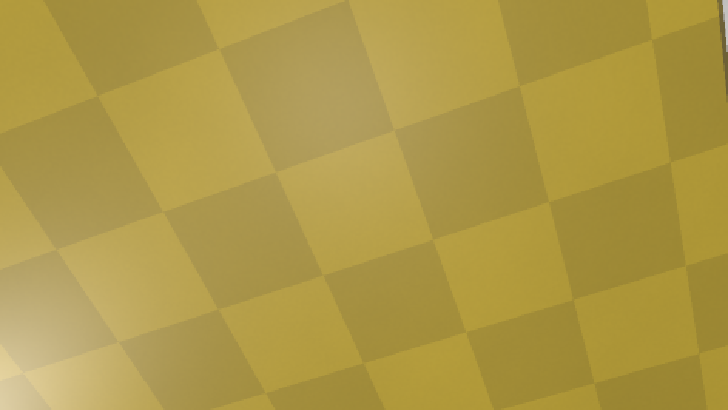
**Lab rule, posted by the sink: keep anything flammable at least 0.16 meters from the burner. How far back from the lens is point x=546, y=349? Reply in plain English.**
Point x=546, y=349 sits about 0.11 meters away.

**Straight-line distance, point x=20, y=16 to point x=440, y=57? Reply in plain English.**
Just about 0.07 meters.

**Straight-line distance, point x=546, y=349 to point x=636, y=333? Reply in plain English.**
Looks like 0.02 meters.

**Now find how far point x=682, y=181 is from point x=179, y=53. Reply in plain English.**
Around 0.09 meters, point to point.

